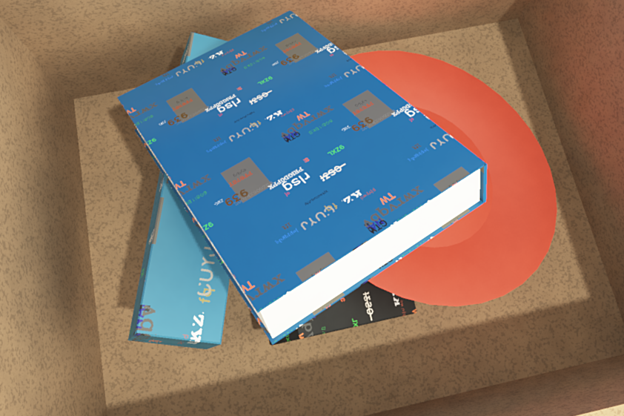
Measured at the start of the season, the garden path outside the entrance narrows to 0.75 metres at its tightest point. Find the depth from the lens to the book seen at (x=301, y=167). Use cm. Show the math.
Actual size: about 12.4 cm
Edge pixels: (193, 222), (395, 91)
Size in the image = sqrt((395 - 193)^2 + (222 - 91)^2) = 241 px
Focal length: about 630 px
Depth = focal length * actual size / size in the image = 630 * 12.4 / 241 = 32.4 cm
